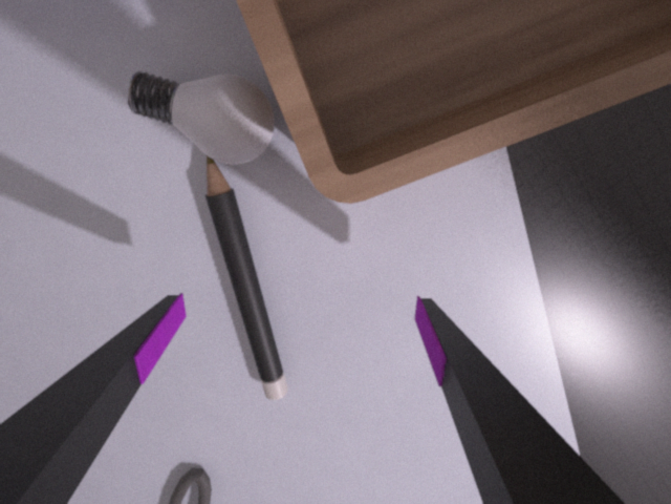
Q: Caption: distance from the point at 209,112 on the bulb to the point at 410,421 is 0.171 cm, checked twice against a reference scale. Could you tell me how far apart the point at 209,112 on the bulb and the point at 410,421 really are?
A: Roughly 0.171 m. The 0.171 cm figure must have the wrong number or unit.
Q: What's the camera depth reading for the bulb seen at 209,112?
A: It's about 0.115 m away.
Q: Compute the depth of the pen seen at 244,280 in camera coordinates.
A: Somewhere near 0.154 m.
